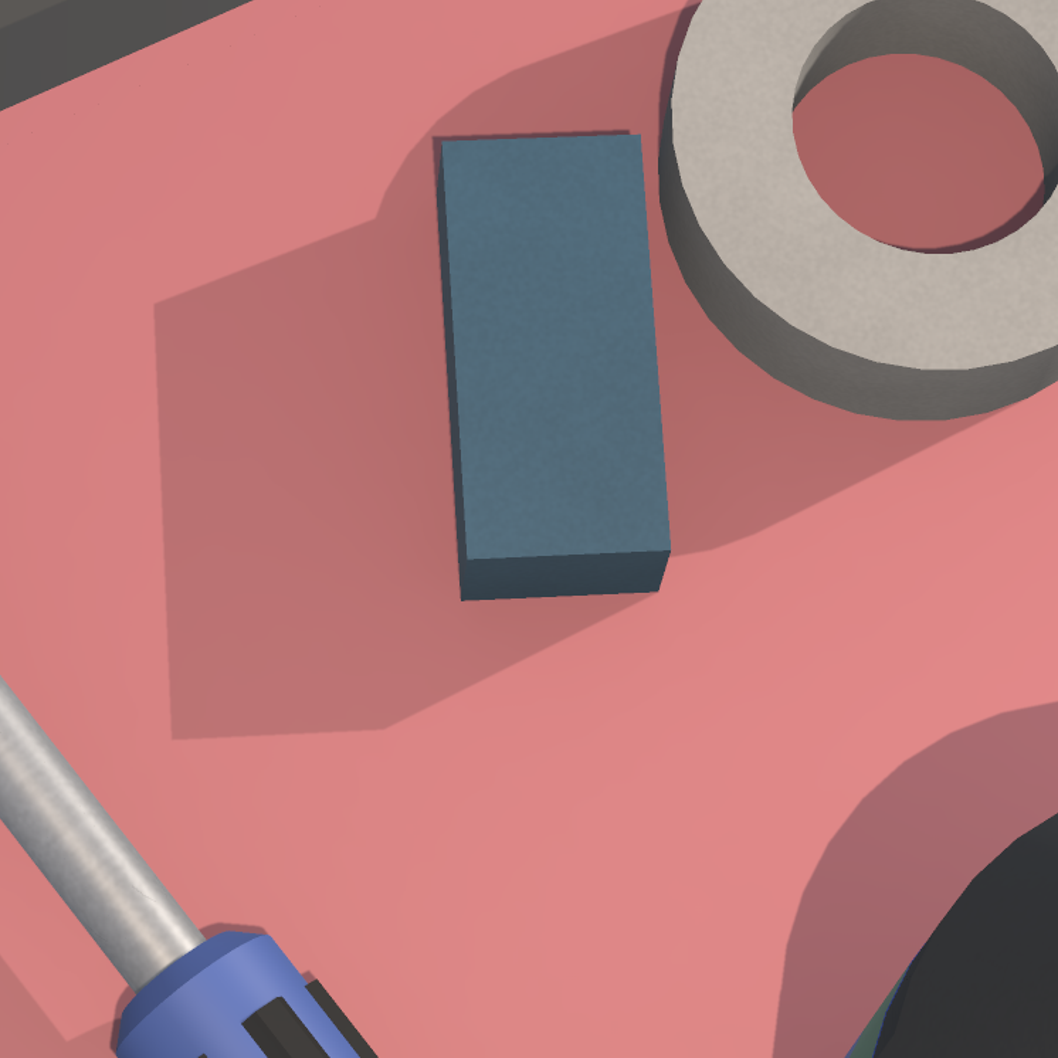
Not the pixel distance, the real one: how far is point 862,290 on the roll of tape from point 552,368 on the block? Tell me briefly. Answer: roughly 3.6cm
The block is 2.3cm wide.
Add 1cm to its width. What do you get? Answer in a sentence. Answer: That comes to 3.3cm.
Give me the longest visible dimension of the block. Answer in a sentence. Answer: It's 5cm long.
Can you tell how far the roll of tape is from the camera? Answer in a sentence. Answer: It's 51cm away.
